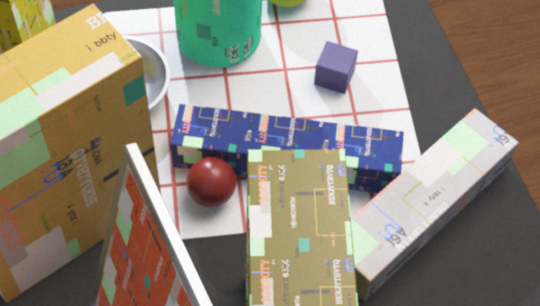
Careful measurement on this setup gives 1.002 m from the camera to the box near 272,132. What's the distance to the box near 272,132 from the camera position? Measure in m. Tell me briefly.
The depth is 1.002 m.
